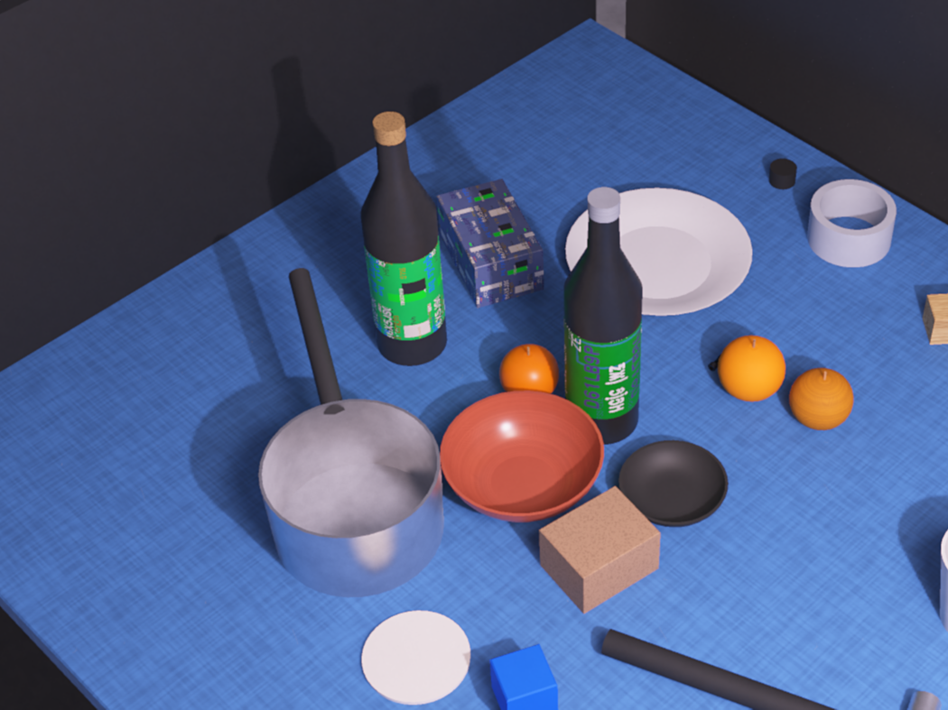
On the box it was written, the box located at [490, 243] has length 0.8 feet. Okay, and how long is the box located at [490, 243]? 0.8 feet
